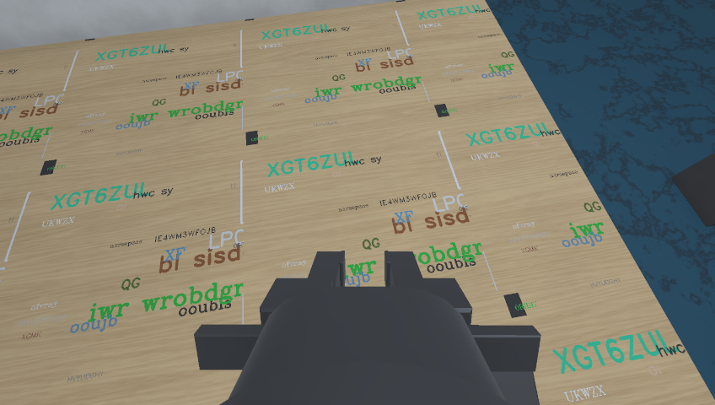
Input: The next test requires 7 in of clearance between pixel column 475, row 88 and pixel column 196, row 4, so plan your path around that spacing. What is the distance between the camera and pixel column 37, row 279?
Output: ~11 in
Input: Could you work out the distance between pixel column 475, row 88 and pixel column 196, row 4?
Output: ~15 in
